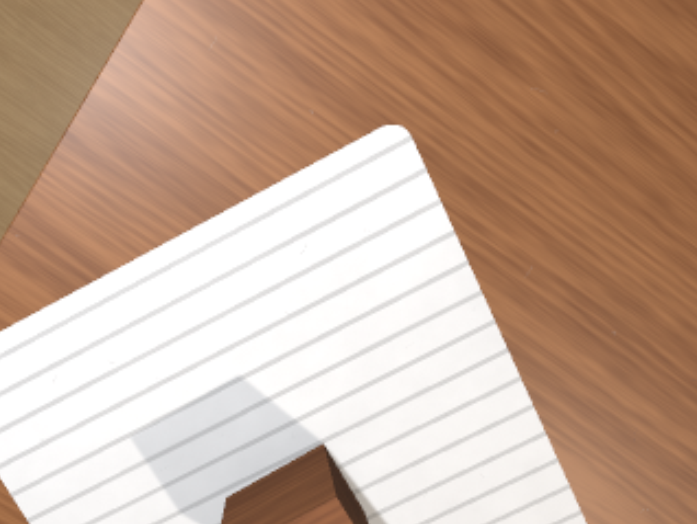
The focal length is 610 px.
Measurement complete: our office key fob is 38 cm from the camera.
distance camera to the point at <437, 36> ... 44 cm
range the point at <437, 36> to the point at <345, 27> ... 6 cm
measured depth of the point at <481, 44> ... 44 cm
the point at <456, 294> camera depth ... 45 cm
